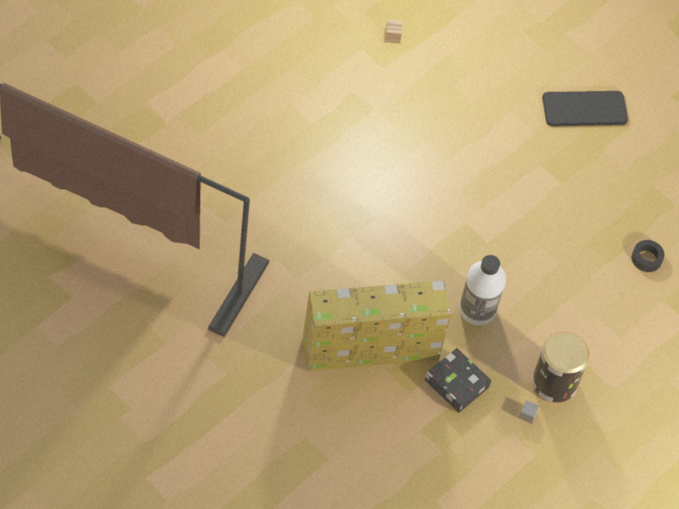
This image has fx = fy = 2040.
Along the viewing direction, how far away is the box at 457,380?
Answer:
3.25 metres.
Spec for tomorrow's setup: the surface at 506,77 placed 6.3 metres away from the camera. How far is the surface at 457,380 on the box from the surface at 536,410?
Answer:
0.13 metres.
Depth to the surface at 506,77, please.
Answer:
3.6 metres.
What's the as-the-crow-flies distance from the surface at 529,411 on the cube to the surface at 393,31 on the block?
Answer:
0.77 metres.
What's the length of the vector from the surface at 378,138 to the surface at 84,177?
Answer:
0.54 metres.
